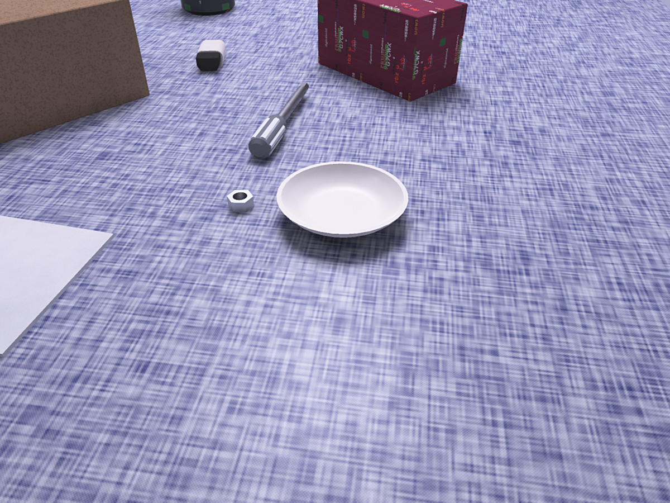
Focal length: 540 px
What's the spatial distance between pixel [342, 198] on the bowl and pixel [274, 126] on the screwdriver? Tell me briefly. The distance from pixel [342, 198] on the bowl to pixel [274, 126] on the screwdriver is 10.3 centimeters.
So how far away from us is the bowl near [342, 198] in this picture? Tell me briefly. The depth of the bowl near [342, 198] is 38.6 centimeters.
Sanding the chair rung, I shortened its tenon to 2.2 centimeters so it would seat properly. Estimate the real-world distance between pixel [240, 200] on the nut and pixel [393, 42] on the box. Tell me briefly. The distance from pixel [240, 200] on the nut to pixel [393, 42] on the box is 24.4 centimeters.
